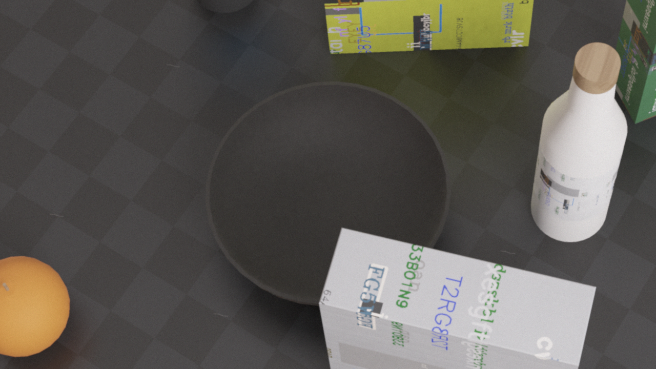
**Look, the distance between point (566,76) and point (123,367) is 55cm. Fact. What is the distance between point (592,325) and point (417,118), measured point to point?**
26.6cm

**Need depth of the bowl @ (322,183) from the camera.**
157.4cm

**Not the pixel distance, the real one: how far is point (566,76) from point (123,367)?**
55cm

